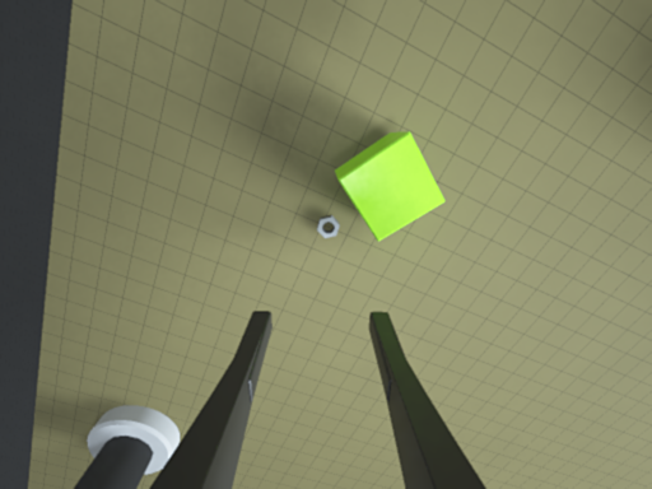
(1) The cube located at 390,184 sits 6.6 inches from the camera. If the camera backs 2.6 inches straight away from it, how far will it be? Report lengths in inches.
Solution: 9.2 inches.
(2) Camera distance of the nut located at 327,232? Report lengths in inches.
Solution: About 8.9 inches.
